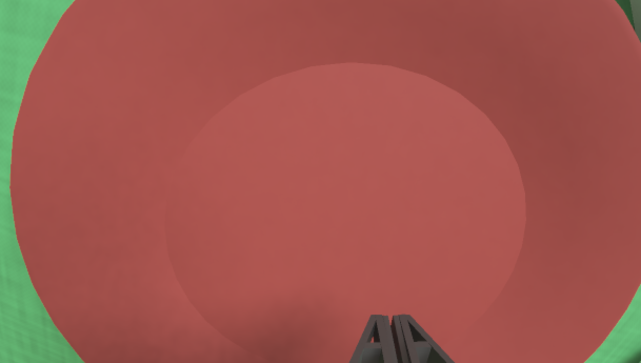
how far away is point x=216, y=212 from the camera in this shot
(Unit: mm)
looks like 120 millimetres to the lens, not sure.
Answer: 118
